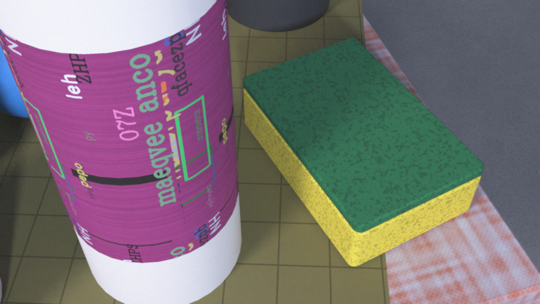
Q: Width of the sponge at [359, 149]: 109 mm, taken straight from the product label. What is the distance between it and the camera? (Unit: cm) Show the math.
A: Physical size ≈ 10.9 cm (given)
Opposite edges: (293, 189), (417, 98)
Size in the image = √((417 - 293)² + (189 - 98)²) = 154 px
Focal length ≈ 640 px
Distance = focal length · physical size / size in the image = 640 · 10.9 / 154 = 45.3 cm
